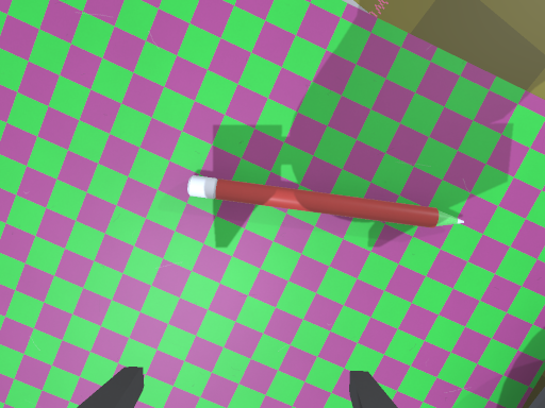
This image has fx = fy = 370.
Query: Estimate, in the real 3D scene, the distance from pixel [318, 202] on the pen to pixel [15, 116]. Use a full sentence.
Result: Taking depth into account, pixel [318, 202] on the pen and pixel [15, 116] are 140 millimetres apart.
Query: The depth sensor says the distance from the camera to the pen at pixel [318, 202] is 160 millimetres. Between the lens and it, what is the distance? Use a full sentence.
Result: Seen from the camera, the pen at pixel [318, 202] lies at a depth of 160 millimetres.
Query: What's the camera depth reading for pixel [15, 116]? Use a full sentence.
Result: Seen from the camera, pixel [15, 116] lies at a depth of 164 millimetres.
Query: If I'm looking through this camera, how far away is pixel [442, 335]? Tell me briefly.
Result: The scene depth at pixel [442, 335] is 178 millimetres.
